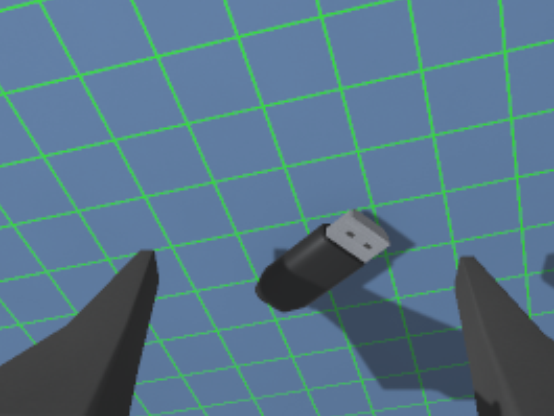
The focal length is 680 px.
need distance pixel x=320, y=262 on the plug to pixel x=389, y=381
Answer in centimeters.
My estimate is 6.8 cm.
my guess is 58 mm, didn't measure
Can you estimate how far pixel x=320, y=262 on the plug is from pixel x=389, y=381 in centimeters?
~6.8 cm
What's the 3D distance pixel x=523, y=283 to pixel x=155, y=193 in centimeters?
That's roughly 10.3 cm.
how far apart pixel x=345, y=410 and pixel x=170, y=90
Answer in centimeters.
Straight line: 13.3 cm.
